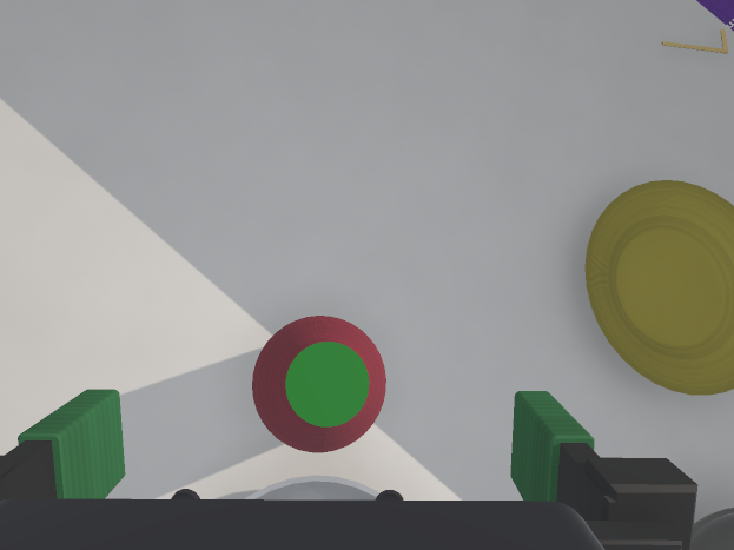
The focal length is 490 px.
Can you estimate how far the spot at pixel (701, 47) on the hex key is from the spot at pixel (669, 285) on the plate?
213 mm
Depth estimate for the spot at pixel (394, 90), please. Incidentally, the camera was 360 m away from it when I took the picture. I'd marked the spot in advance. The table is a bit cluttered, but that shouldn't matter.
That 360 m doesn't fit this picture. I'd estimate 360 mm.
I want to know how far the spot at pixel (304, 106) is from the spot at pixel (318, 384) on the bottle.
236 mm
